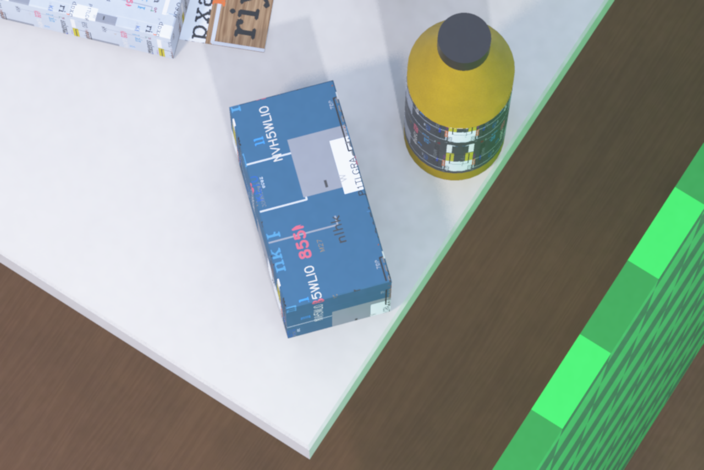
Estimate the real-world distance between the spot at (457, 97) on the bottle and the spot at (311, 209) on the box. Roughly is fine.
0.1 m.

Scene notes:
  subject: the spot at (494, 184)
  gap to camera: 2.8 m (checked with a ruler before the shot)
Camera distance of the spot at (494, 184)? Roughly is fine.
2.8 m.

